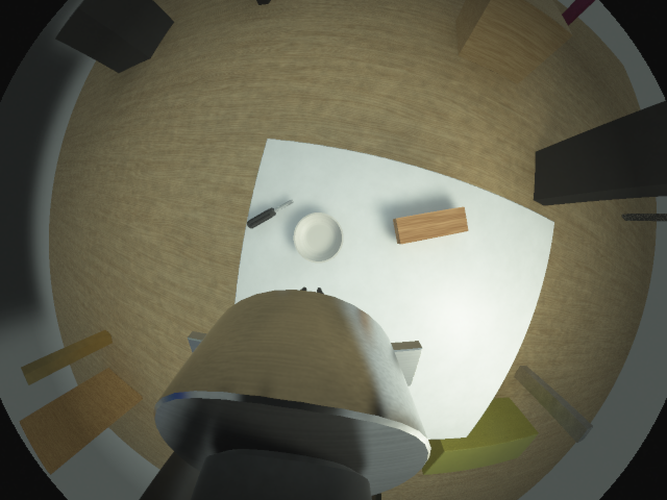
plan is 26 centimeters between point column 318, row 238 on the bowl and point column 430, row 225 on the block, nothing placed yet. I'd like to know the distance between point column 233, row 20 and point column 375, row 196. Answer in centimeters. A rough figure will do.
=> 206
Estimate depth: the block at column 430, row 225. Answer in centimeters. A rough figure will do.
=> 38
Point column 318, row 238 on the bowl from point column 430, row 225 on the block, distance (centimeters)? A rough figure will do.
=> 21
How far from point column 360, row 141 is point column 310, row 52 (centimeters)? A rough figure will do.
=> 72
